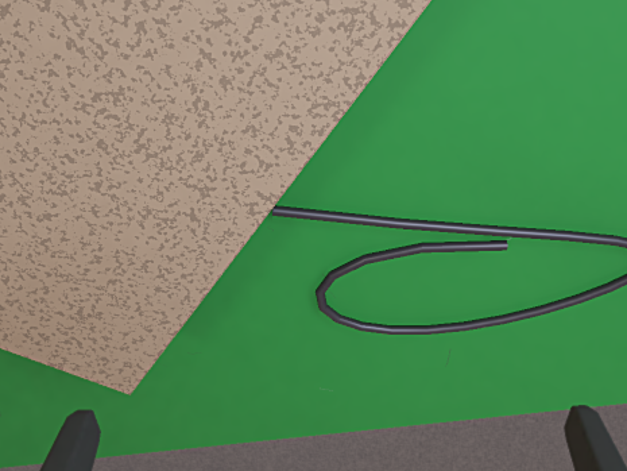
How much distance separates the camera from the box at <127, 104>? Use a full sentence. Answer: The range from the camera to the box at <127, 104> is 19.9 cm.
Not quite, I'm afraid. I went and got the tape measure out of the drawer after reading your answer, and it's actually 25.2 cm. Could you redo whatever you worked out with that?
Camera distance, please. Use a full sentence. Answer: The depth at the box at <127, 104> is 25.2 cm.
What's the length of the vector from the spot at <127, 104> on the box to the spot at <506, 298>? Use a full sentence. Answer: From the spot at <127, 104> on the box to the spot at <506, 298> it is 24.3 cm.
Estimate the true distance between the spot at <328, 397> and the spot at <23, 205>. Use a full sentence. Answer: The direct distance between the spot at <328, 397> and the spot at <23, 205> works out to 24.7 cm.
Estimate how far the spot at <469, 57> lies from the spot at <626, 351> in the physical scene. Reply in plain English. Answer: Straight-line distance, the spot at <626, 351> to the spot at <469, 57>: 23 cm.
